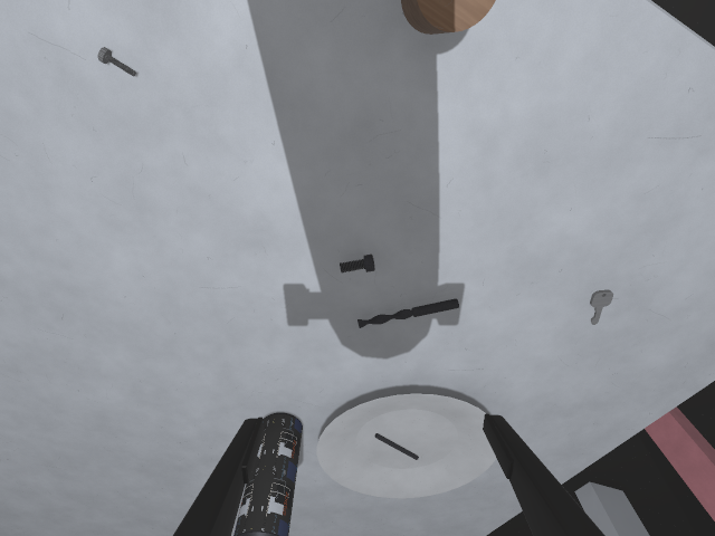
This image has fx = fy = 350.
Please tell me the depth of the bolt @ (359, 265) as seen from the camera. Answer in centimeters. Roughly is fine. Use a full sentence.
In camera coordinates, the bolt @ (359, 265) has a depth of 32 cm.
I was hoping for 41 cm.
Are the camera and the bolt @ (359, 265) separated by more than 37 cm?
no
